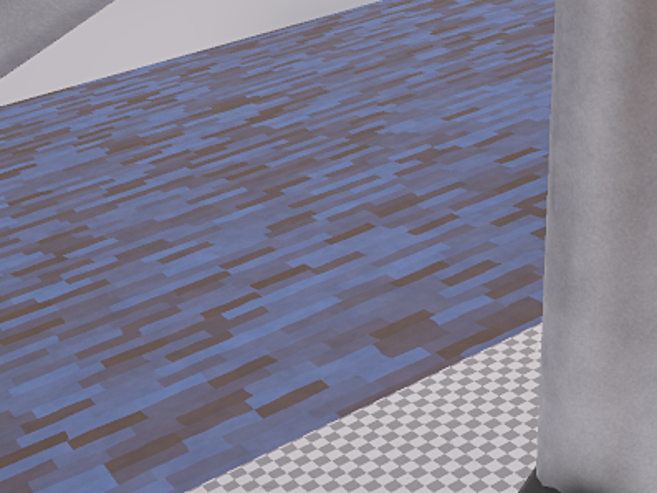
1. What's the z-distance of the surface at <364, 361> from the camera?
7.3ft
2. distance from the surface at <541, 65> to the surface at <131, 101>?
5.4ft
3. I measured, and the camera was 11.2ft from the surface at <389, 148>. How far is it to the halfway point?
5.6ft
